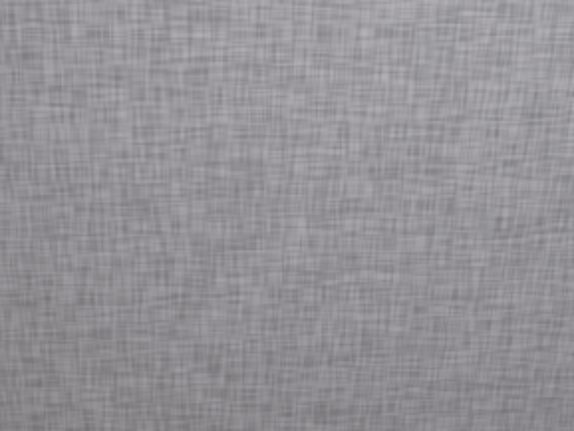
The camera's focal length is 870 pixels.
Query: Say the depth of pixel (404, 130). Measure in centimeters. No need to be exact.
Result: 42 cm
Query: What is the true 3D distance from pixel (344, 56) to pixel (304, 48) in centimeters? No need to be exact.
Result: 2 cm
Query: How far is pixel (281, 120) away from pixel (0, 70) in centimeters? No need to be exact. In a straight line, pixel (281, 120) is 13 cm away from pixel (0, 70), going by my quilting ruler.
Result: 13 cm
